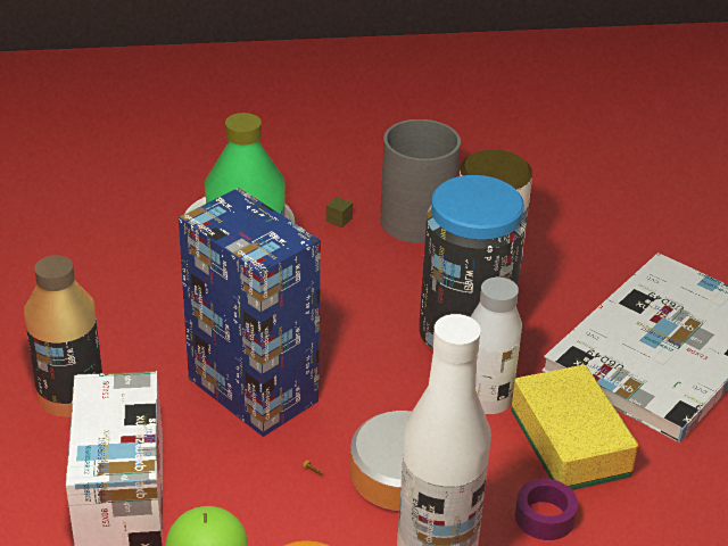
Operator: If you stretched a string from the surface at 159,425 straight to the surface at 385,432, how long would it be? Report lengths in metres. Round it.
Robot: about 0.18 meters
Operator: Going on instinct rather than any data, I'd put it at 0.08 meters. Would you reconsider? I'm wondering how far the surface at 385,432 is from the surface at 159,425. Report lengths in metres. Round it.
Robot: about 0.18 meters
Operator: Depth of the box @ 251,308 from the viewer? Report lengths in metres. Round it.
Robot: about 1.06 meters
